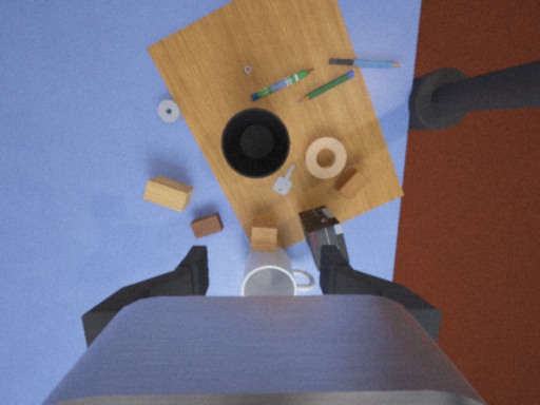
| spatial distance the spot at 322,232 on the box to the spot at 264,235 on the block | 10 cm |
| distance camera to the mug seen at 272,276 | 48 cm |
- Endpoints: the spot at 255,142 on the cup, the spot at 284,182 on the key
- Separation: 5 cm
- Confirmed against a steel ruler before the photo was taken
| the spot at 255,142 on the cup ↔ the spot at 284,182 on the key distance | 5 cm |
